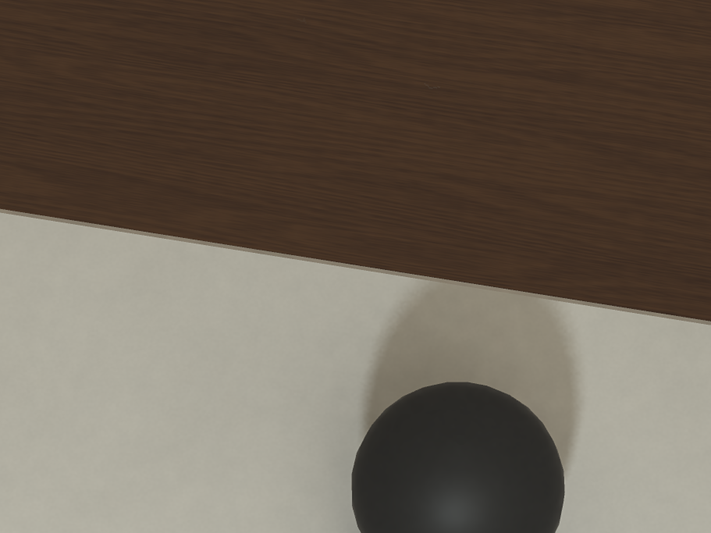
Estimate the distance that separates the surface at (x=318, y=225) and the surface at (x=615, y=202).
~131 mm
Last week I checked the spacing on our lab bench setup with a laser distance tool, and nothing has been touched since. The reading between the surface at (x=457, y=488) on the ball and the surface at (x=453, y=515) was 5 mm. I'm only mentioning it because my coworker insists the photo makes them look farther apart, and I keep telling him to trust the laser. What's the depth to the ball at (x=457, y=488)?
It's 629 mm away.
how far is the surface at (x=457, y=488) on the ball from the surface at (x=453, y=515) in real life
From what you told me, 5 mm.
